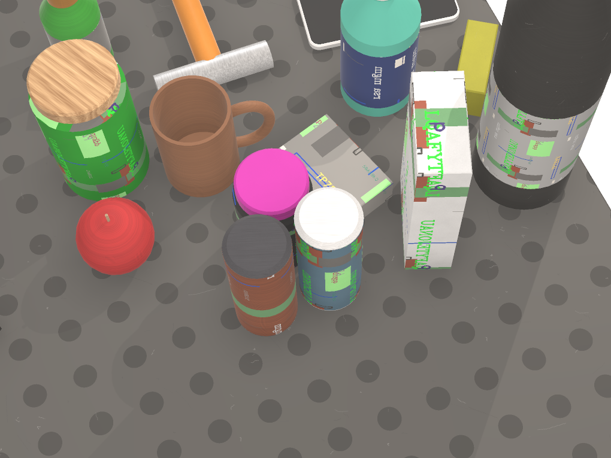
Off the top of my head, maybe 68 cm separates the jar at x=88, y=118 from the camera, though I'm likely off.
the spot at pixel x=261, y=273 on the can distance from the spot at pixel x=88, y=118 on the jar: 19.1 cm
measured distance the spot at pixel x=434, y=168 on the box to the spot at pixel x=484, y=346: 19.9 cm
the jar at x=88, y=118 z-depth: 87.9 cm
